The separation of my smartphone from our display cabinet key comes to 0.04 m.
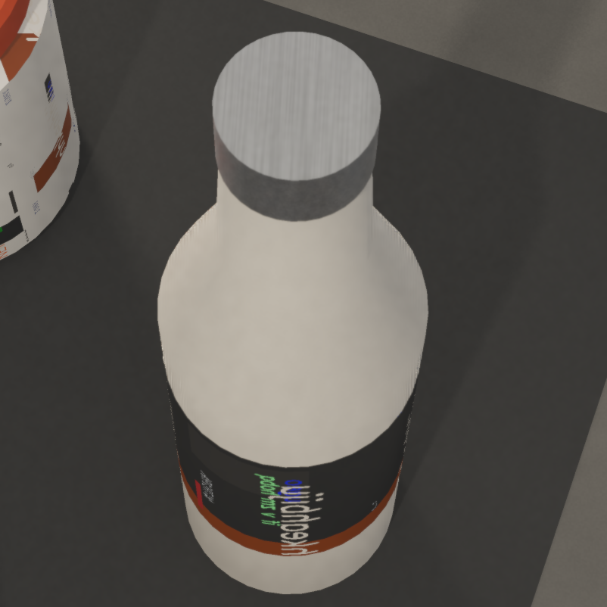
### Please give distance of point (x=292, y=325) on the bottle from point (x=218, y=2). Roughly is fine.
0.25 m.

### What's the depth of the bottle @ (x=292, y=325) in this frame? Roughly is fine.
0.4 m.

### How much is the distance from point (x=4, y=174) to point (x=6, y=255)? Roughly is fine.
0.05 m.

